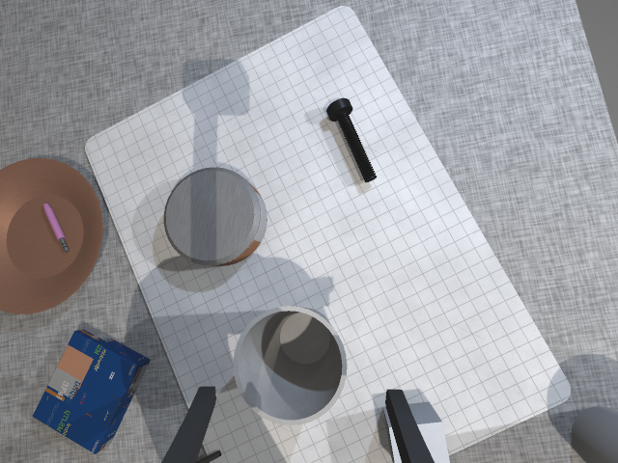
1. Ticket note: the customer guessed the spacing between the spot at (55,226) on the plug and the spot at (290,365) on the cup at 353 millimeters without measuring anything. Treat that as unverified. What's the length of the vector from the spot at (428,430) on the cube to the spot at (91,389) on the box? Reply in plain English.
That's roughly 279 millimeters.
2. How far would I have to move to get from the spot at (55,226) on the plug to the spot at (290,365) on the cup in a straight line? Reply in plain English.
The distance is about 259 millimeters.
